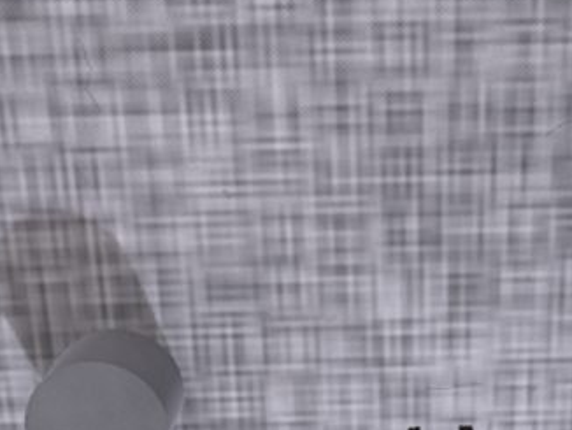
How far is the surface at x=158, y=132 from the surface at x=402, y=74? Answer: 0.087 meters
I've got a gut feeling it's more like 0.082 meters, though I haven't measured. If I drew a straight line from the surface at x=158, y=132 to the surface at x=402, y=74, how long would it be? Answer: 0.087 meters
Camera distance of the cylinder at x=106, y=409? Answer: 0.306 meters
